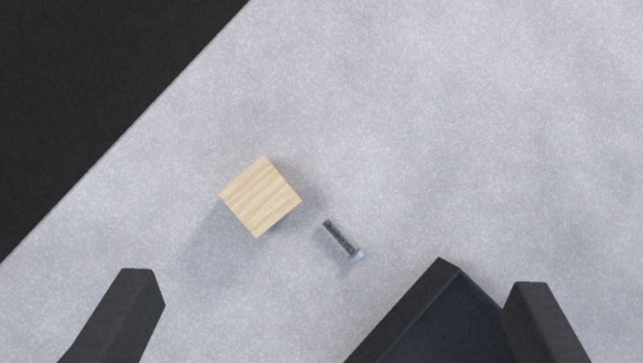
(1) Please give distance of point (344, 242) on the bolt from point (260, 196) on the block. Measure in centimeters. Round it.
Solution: 7 centimetres.
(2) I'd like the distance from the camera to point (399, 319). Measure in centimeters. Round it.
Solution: 24 centimetres.
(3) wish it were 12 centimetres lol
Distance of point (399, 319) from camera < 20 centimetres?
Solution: No.
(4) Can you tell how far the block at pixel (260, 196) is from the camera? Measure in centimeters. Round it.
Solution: 22 centimetres.
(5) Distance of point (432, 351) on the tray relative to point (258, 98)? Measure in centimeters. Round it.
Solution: 21 centimetres.
